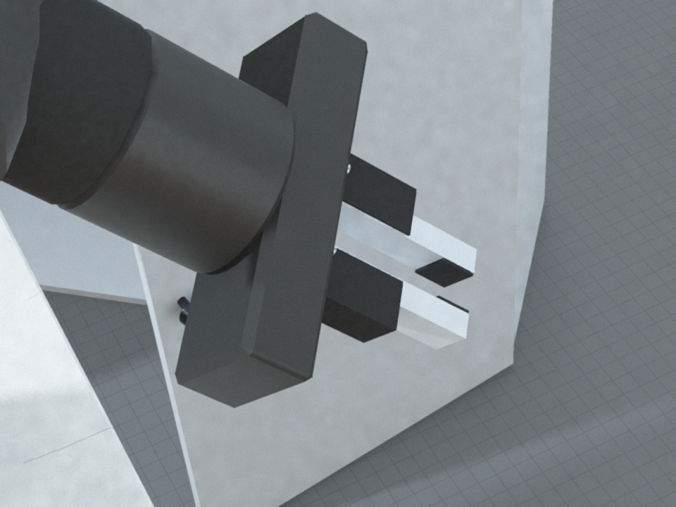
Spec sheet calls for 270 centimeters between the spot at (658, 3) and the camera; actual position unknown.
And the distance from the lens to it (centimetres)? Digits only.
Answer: 235.9
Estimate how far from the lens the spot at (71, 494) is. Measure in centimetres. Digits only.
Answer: 87
